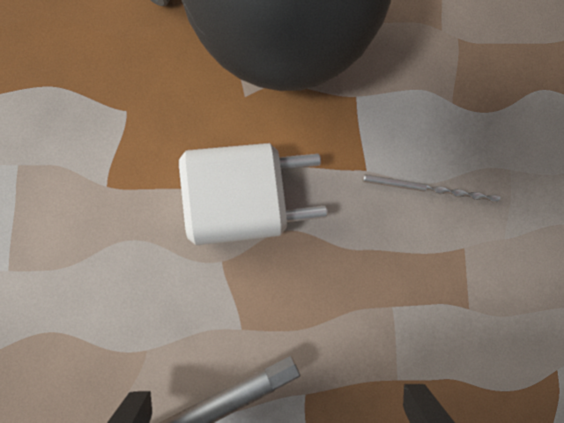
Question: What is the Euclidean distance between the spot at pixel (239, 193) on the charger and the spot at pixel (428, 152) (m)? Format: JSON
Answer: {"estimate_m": 0.08}

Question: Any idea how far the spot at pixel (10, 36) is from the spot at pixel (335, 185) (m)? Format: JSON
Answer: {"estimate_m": 0.132}

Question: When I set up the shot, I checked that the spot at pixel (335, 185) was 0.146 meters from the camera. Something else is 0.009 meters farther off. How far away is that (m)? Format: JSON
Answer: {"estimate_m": 0.155}

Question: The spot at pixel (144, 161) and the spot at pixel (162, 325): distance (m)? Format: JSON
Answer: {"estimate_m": 0.064}

